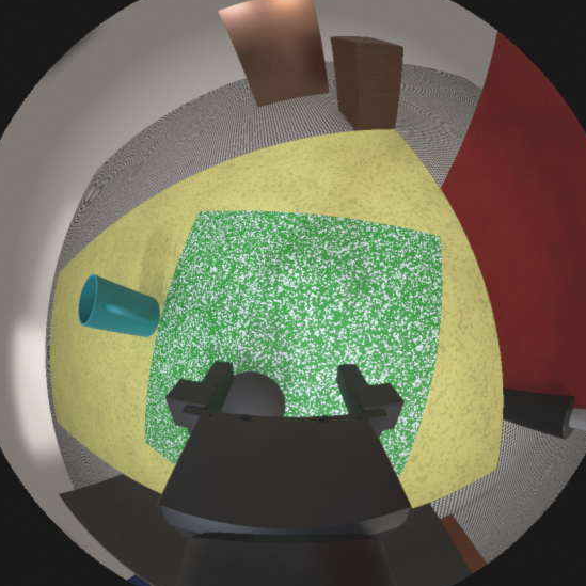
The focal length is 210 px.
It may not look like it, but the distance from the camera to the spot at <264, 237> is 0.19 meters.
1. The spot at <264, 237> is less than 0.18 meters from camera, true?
No.
